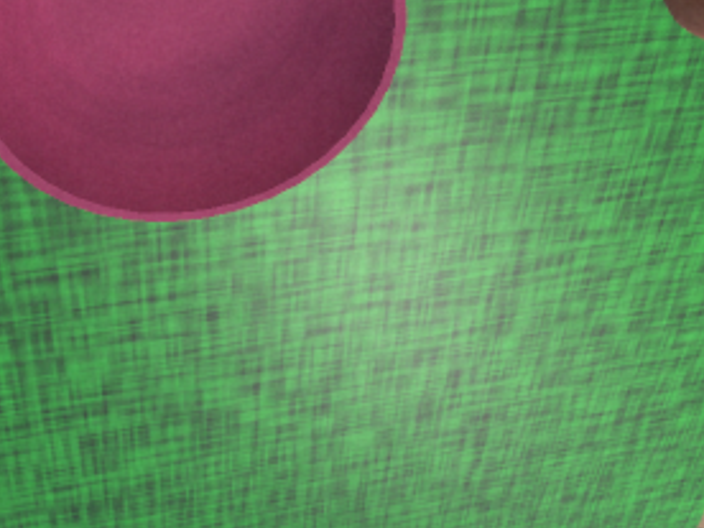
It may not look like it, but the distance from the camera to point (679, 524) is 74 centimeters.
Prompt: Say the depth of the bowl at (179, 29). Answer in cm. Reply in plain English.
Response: The depth is 40.6 centimeters.

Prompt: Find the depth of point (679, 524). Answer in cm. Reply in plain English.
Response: The camera is 74 centimeters from point (679, 524).

